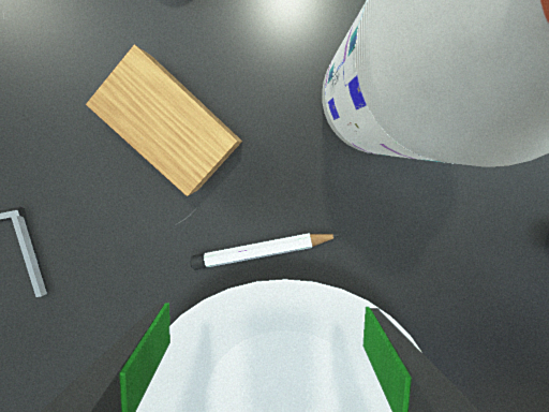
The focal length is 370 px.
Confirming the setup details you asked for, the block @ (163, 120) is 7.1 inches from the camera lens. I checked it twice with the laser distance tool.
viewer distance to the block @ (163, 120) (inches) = 7.1
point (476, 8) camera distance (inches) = 2.6
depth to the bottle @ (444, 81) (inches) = 3
